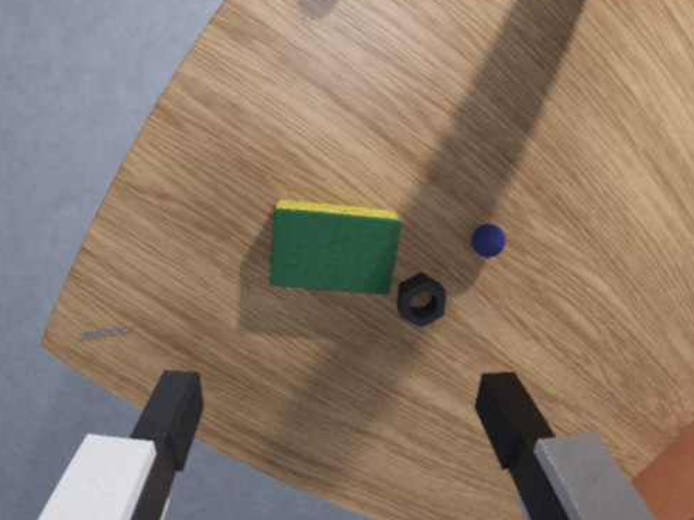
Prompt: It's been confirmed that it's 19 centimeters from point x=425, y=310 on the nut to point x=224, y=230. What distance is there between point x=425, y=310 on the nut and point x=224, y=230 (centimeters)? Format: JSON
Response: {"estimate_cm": 19}

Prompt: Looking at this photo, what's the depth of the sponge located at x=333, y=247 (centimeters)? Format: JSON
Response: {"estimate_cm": 36.3}

